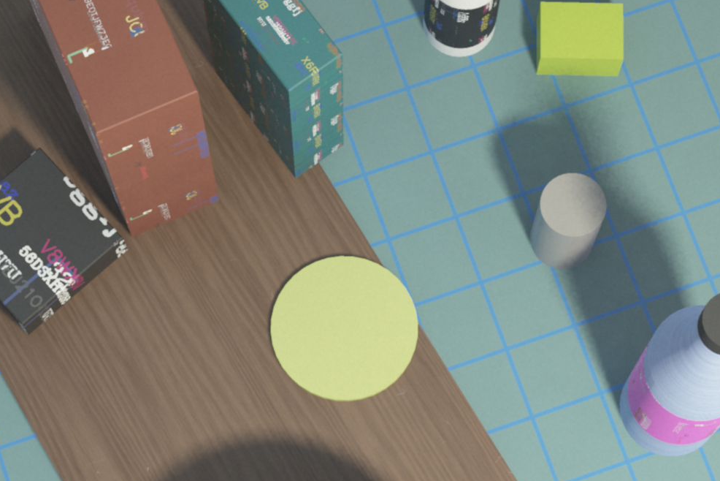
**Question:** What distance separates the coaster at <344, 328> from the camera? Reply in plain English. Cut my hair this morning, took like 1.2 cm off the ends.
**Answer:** Roughly 137.9 cm from the viewpoint.

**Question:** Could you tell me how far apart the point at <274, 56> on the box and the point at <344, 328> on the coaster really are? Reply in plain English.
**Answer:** Approximately 20.4 cm.

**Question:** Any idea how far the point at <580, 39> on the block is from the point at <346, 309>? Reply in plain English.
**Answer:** 22 cm

